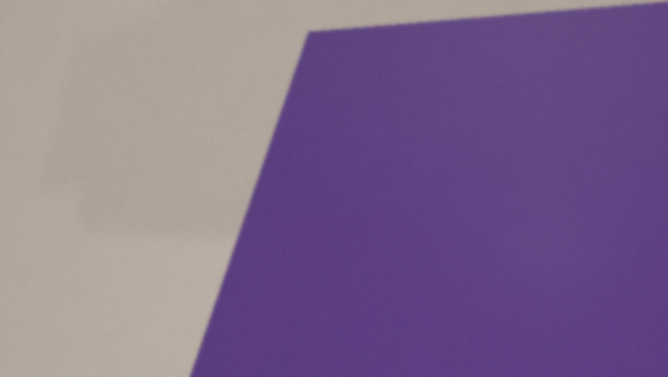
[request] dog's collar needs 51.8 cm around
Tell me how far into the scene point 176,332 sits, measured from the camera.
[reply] 148.2 cm.
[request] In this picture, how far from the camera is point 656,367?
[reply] 38.7 cm.
